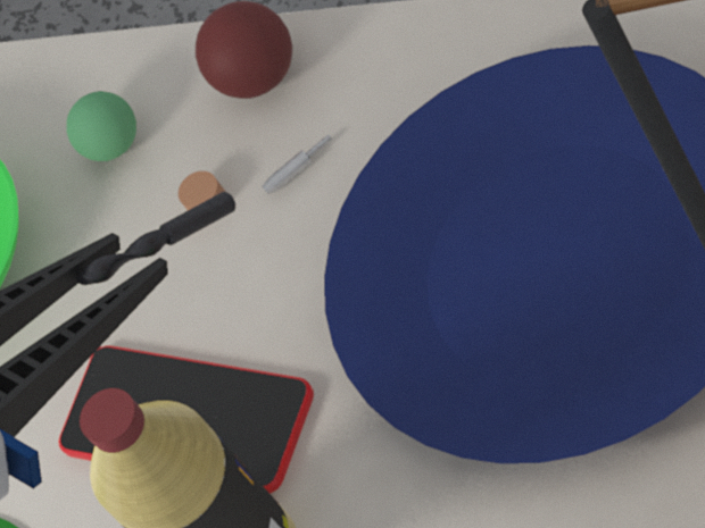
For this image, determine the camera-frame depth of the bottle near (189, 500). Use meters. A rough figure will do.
1.4

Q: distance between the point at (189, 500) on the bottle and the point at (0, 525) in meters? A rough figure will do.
0.2

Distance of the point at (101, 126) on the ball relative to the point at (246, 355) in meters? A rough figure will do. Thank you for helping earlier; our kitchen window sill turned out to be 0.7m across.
0.2

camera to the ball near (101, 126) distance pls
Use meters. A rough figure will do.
1.7

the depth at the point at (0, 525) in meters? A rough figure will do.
1.6

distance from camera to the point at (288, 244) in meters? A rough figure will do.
1.7

